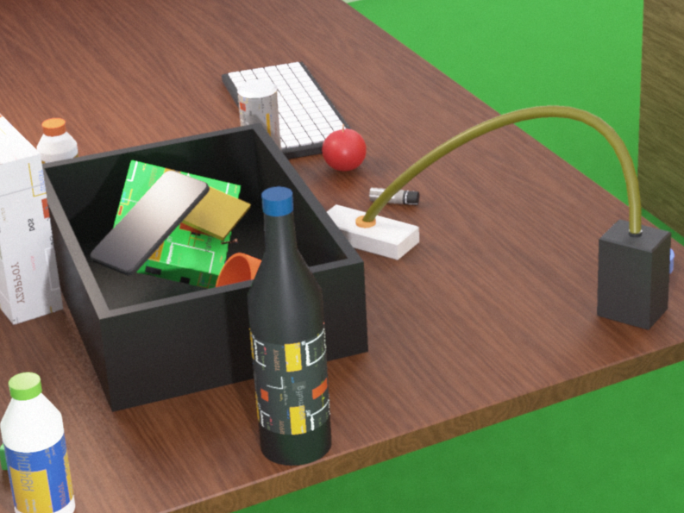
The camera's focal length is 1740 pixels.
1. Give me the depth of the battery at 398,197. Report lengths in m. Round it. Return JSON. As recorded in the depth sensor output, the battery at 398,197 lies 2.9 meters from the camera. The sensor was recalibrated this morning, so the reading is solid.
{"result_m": 2.9}
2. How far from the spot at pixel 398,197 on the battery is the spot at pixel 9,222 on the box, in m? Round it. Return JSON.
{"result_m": 0.7}
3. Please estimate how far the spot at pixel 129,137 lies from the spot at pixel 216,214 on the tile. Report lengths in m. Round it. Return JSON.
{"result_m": 0.6}
